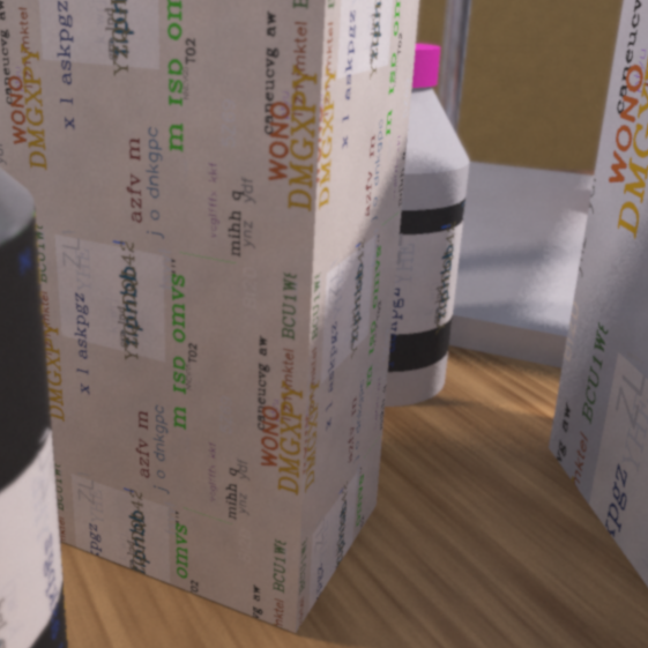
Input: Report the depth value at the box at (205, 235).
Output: The box at (205, 235) sits about 18.5 cm away.
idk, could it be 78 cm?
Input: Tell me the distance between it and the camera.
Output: Around 18.5 cm.
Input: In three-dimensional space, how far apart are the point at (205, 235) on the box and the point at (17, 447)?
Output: They're about 8.9 cm apart.
